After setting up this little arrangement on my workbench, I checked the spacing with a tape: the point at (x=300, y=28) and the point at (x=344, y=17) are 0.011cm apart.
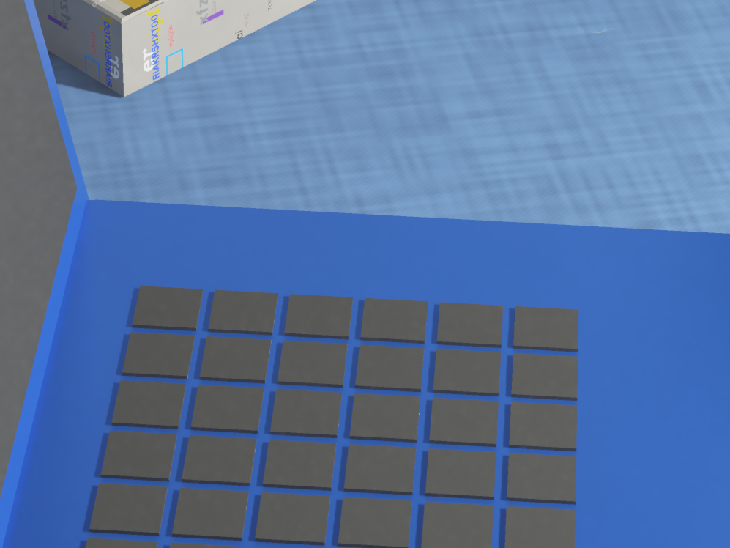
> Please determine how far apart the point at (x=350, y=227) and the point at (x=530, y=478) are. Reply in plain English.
Roughly 10.8cm.
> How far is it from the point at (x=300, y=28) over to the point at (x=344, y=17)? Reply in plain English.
Roughly 1.4cm. The 0.011cm figure must have the wrong number or unit.
